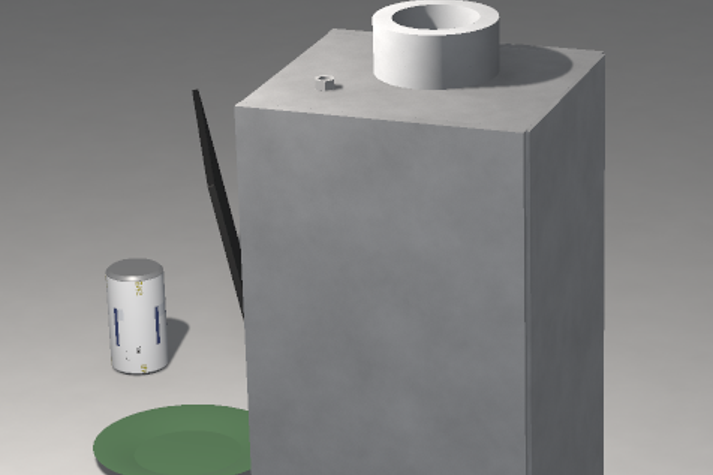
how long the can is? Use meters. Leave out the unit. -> 0.13
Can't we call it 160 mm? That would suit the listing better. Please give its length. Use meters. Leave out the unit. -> 0.13
